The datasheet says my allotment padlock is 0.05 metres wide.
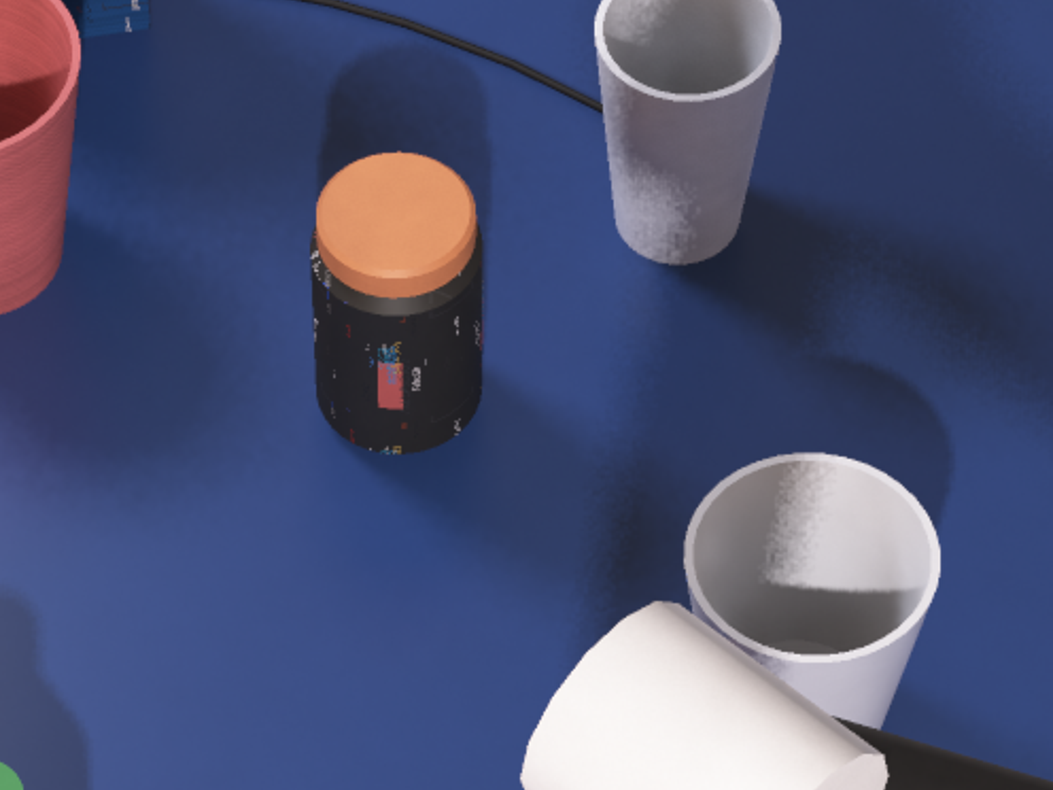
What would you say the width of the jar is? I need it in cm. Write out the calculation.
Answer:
Distance: about 177.5 cm
Endpoints: (313, 303), (480, 303)
Size in pixels = 480 - 313 = 167 px
Focal length: about 5080 px
Real size = distance * size in pixels / focal length = 177.5 * 167 / 5080 = 5.8 cm
